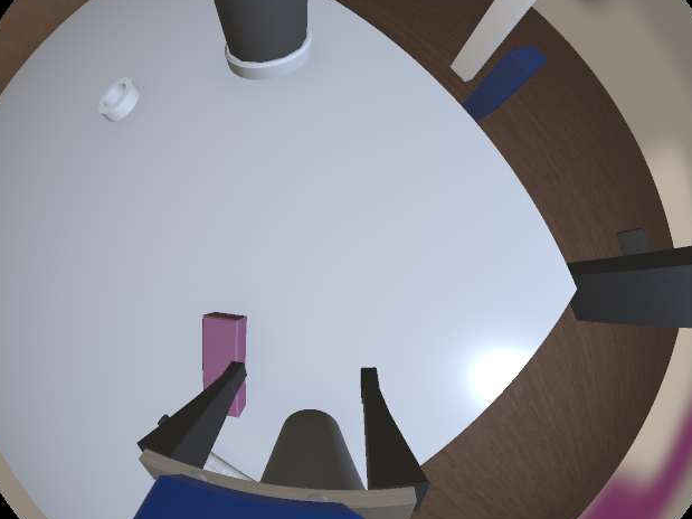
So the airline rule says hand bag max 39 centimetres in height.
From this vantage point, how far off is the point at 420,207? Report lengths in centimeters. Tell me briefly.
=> Close to 20.8 centimetres.
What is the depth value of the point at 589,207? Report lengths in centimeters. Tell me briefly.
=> Close to 136.4 centimetres.
